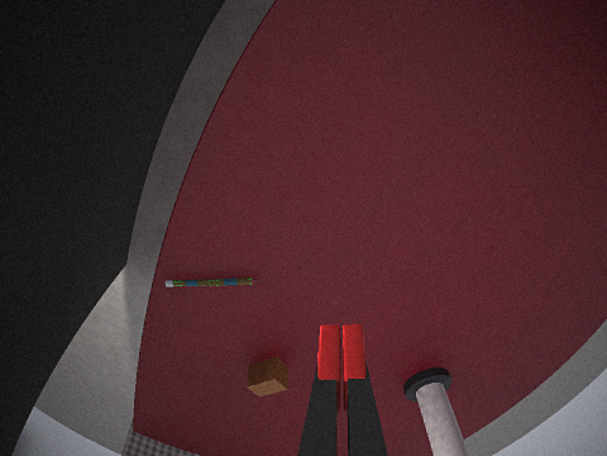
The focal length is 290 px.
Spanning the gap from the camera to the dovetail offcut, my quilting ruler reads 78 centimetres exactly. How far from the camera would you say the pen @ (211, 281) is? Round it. ~33 centimetres
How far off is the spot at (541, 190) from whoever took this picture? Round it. ~28 centimetres
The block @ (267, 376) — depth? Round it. ~37 centimetres
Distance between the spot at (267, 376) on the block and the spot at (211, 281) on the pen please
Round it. ~16 centimetres
